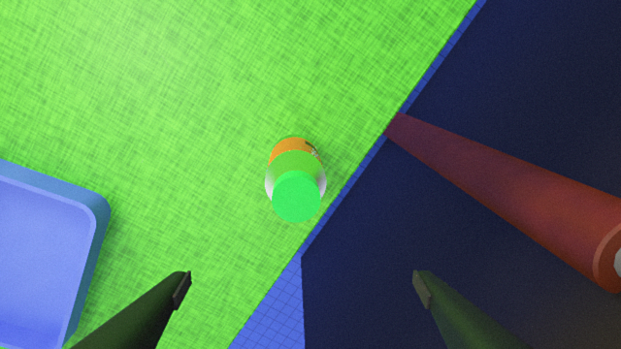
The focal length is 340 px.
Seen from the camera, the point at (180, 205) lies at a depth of 31.6 cm.
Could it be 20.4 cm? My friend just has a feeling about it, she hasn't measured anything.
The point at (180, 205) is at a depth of 31.6 cm.
